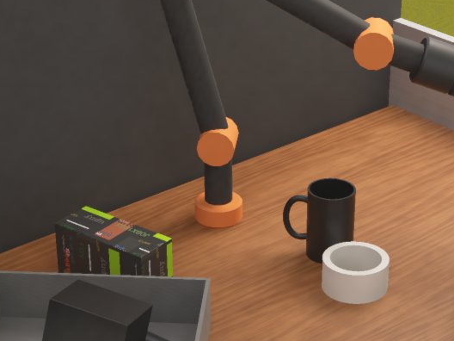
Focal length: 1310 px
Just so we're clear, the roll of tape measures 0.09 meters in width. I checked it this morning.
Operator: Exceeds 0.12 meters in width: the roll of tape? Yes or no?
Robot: no
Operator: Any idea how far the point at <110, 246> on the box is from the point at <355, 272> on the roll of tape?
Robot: about 0.34 meters
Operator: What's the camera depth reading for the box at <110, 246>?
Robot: about 1.77 meters
